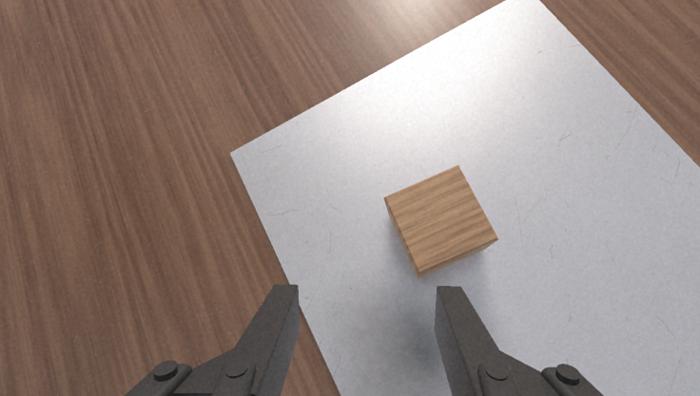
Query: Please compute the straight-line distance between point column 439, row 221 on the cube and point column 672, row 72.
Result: approx 17 cm
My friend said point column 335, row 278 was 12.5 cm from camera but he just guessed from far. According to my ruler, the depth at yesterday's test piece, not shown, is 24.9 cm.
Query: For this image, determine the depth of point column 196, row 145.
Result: 23.5 cm or so.
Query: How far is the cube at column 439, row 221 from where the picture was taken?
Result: Its depth is about 15.6 cm.
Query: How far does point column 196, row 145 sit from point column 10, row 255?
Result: roughly 13 cm
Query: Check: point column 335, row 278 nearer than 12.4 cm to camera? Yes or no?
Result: No.
